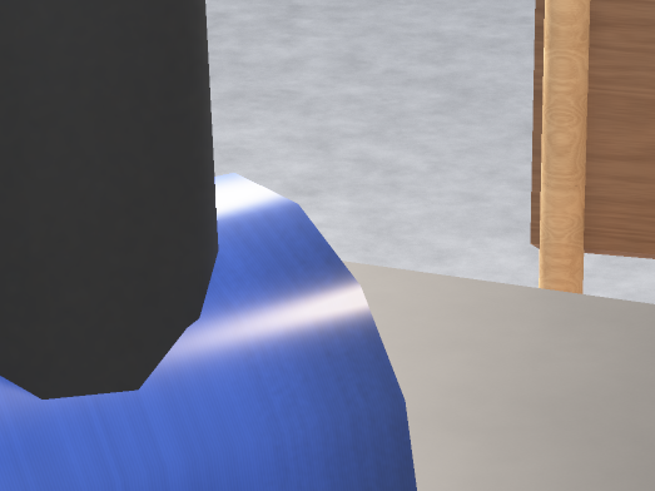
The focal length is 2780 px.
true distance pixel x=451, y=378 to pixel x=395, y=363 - 2.5 cm.
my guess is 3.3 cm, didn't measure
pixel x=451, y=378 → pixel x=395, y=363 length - 2.5 cm.
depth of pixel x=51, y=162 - 48.2 cm.
